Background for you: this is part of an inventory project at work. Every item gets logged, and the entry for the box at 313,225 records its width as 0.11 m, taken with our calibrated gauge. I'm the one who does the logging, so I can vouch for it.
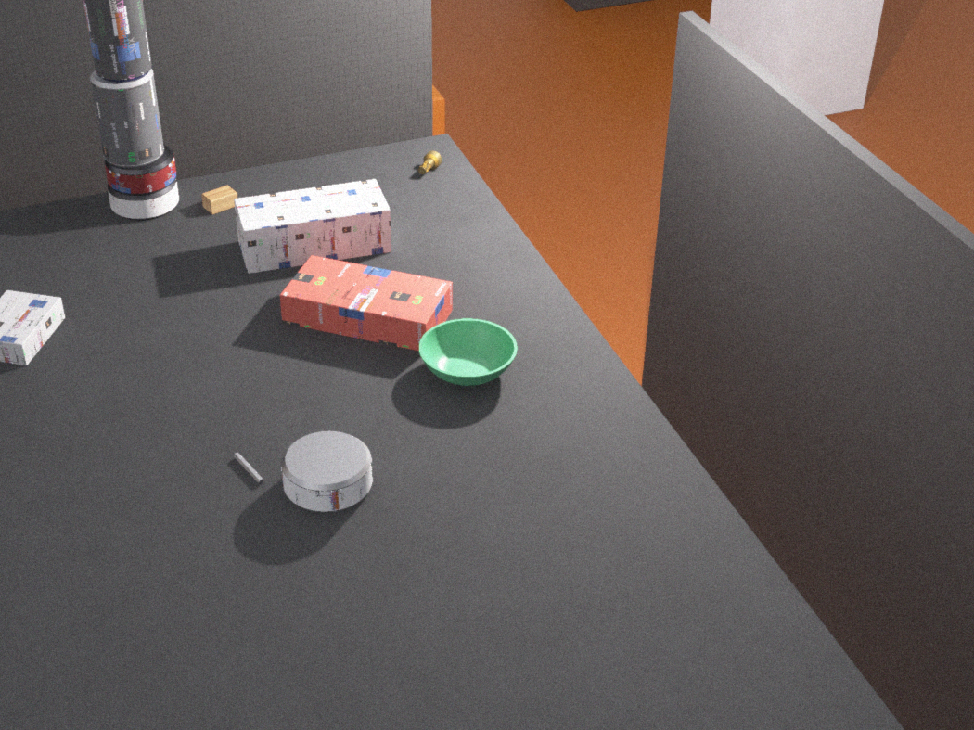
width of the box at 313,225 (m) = 0.11
